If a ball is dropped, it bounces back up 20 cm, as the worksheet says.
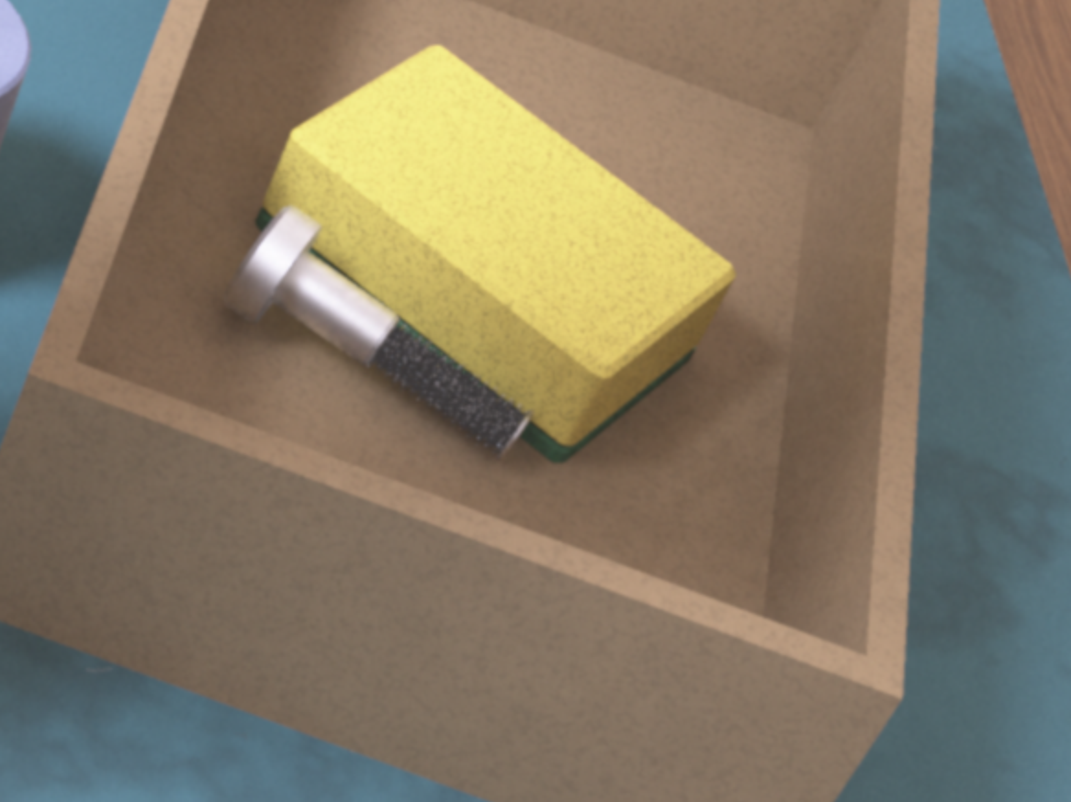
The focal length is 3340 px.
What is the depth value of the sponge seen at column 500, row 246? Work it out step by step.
Real size ≈ 11.1 cm
Endpoints: (326, 112), (662, 380)
Size in the image = √((662 - 326)² + (380 - 112)²) = 430 px
Depth = focal length · real size / size in the image = 3340 · 11.1 / 430 = 86.2 cm
